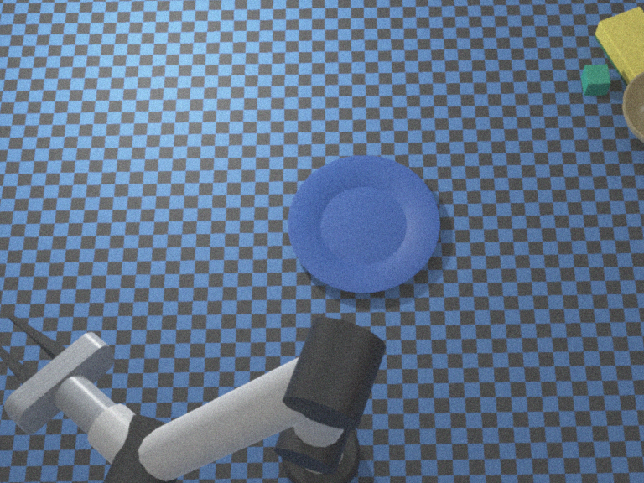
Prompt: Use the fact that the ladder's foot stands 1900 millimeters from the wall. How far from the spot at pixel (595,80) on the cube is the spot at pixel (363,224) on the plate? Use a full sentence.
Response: The Euclidean distance from the spot at pixel (363,224) on the plate to the spot at pixel (595,80) on the cube measures 394 millimeters.

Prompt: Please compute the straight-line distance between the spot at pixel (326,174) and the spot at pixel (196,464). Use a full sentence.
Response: Going straight from the spot at pixel (326,174) to the spot at pixel (196,464) covers 511 millimeters.

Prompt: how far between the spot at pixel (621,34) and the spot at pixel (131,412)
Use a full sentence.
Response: The spot at pixel (621,34) and the spot at pixel (131,412) are 875 millimeters apart.

